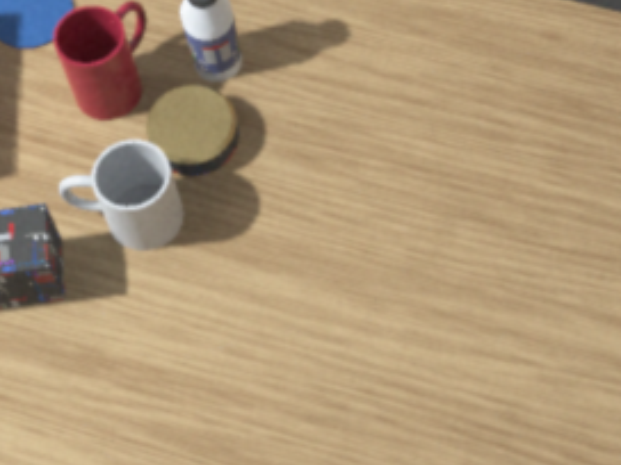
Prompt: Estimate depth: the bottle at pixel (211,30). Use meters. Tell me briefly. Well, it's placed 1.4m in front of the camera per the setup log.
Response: 1.4m.

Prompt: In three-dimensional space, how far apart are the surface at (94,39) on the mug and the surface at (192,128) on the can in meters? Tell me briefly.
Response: 0.11m

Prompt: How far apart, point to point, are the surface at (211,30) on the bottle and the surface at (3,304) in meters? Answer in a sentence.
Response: It comes to 0.27m.

